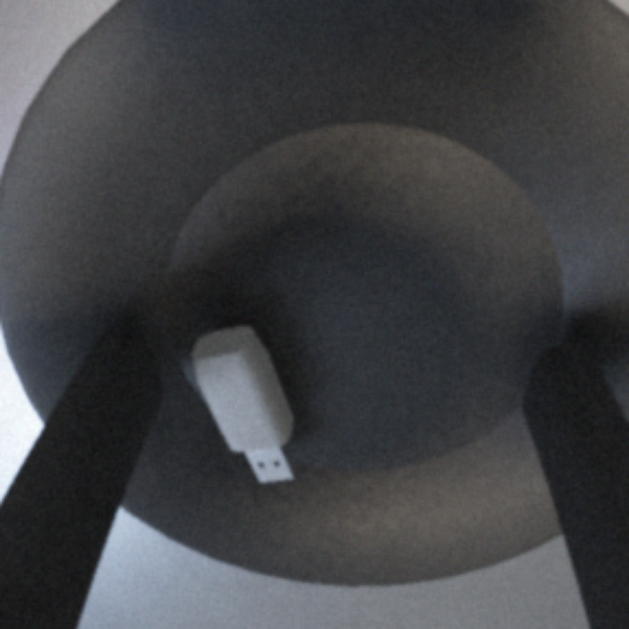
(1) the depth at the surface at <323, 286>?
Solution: 0.101 metres
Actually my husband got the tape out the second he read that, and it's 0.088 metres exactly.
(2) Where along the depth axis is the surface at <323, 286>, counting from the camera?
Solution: 0.088 metres
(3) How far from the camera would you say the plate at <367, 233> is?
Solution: 0.083 metres
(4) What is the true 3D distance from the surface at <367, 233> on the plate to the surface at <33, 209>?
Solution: 0.053 metres
